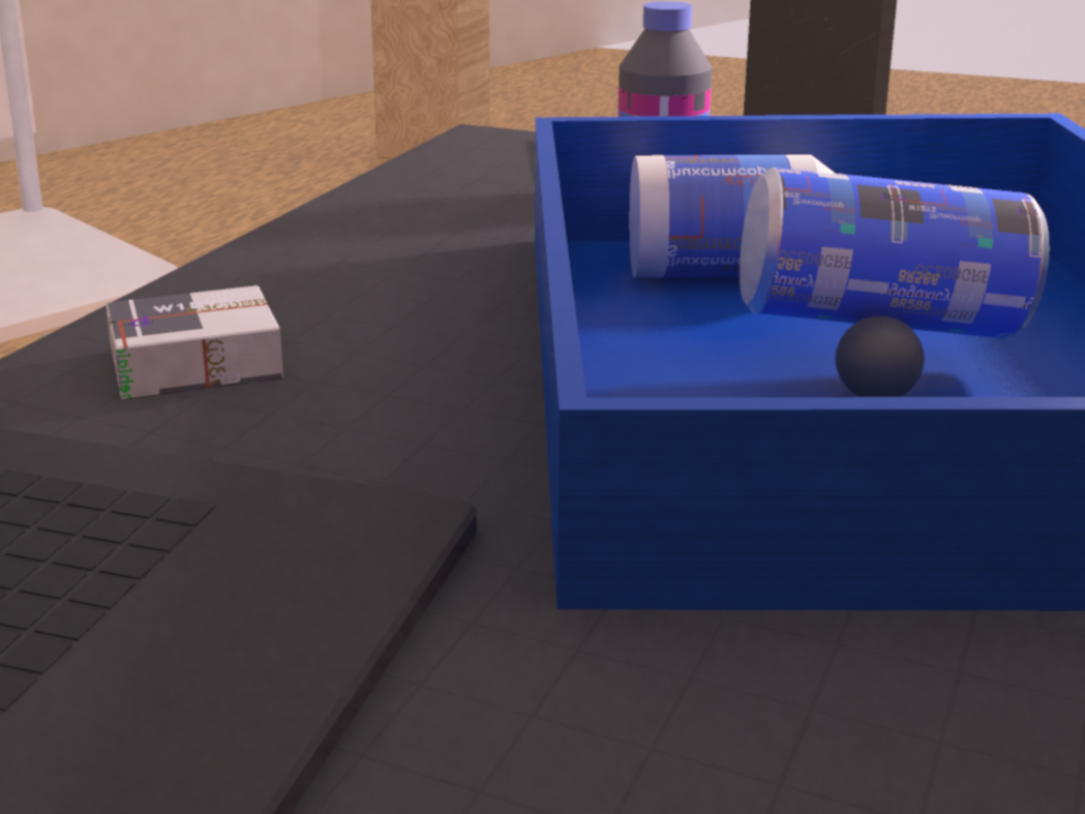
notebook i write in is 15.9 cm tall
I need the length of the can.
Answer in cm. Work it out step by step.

Depth ≈ 63.8 cm
Opposite edges: (742, 238), (1047, 269)
Size in the image = √((1047 − 742)² + (269 − 238)²) = 307 px
Focal length ≈ 1430 px
Physical size = depth × size in the image ÷ focal length = 63.8 × 307 ÷ 1430 = 13.7 cm
